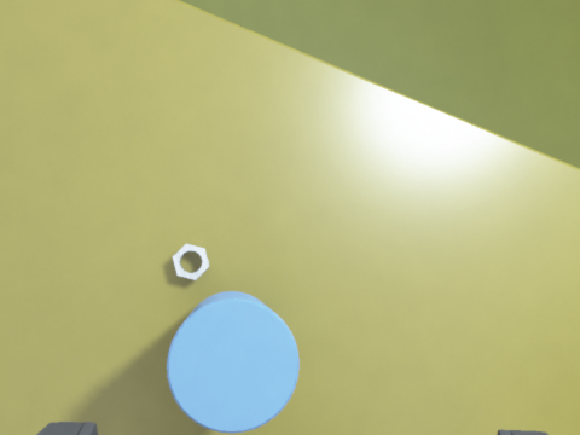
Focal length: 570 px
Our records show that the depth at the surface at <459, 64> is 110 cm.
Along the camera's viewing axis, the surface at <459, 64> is 110 cm out.
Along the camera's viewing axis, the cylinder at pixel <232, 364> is 18 cm out.
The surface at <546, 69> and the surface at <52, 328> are 112 cm apart.
